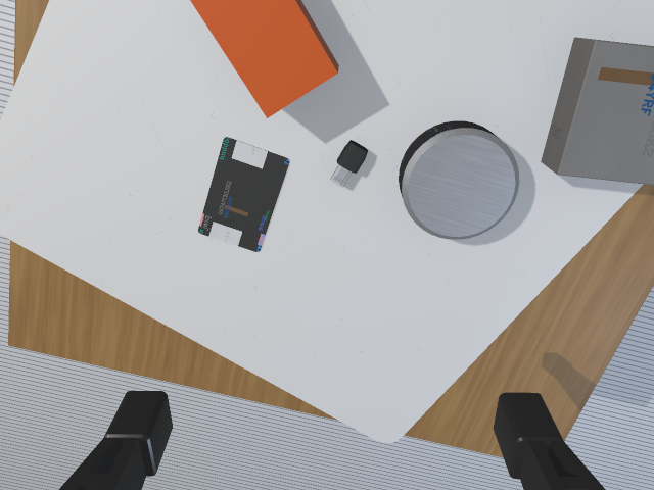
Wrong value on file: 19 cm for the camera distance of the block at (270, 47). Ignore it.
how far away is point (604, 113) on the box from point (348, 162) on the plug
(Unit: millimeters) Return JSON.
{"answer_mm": 178}

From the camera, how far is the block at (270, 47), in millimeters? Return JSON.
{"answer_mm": 338}

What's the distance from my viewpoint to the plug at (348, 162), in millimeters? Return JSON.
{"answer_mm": 406}

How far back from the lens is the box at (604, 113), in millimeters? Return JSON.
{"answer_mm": 364}

